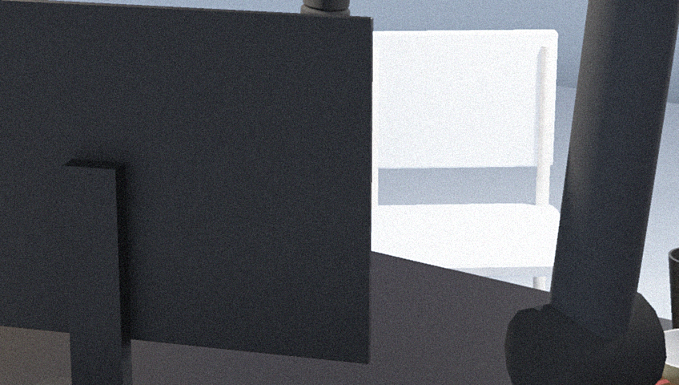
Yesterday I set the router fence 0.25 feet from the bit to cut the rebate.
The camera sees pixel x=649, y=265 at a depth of 15.8 feet.
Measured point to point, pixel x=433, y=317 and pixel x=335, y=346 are 1.4 feet apart.
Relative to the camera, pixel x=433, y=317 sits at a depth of 6.7 feet.
